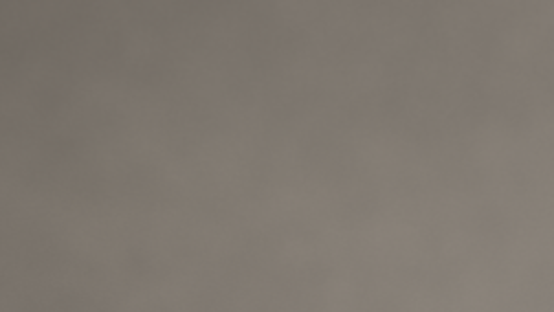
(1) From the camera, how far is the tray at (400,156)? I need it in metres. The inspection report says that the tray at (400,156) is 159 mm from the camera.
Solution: The distance between the lens and the tray at (400,156) is 0.159 m.
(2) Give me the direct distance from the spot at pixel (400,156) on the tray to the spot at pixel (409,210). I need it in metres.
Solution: As the crow flies, the spot at pixel (400,156) on the tray to the spot at pixel (409,210) is 0.013 m.
